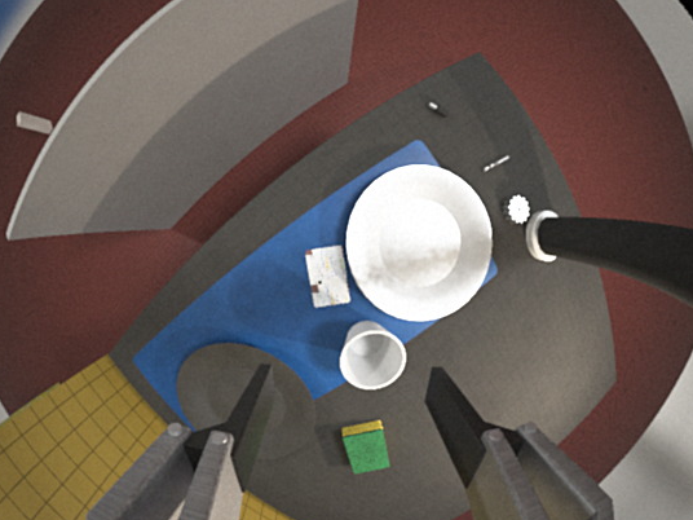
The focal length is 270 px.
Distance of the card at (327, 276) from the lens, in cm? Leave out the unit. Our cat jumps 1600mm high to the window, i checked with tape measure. 40.2
